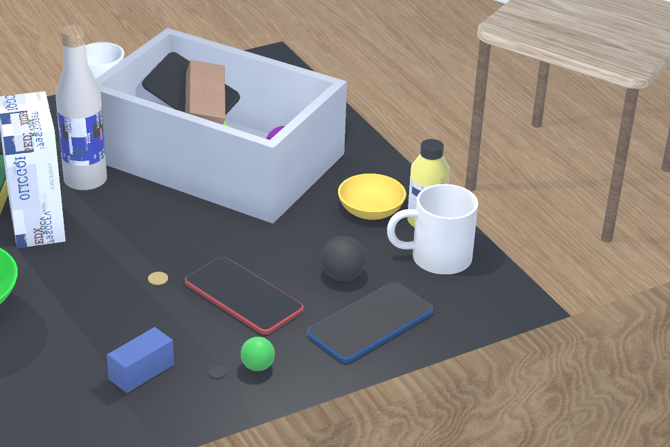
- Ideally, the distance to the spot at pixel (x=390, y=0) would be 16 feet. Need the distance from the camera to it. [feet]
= 14.8
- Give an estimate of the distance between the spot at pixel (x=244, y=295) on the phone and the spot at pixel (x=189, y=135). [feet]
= 0.8
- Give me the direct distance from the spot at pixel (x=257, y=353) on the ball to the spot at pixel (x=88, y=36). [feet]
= 9.2
